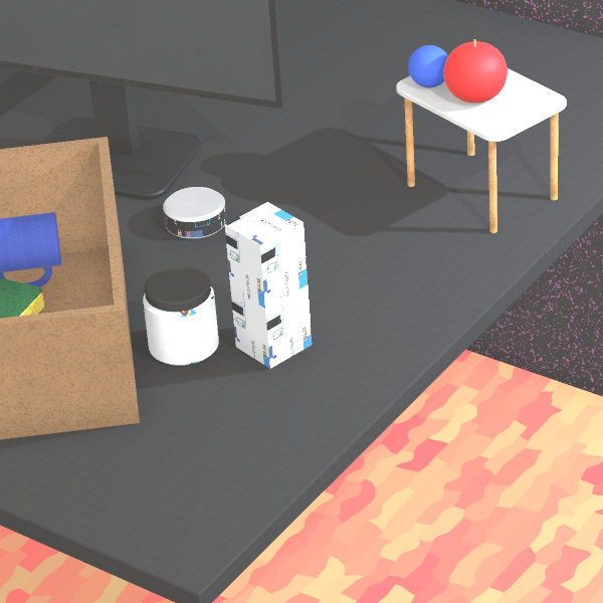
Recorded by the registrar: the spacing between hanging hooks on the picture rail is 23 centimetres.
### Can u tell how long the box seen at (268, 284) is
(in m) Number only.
0.2

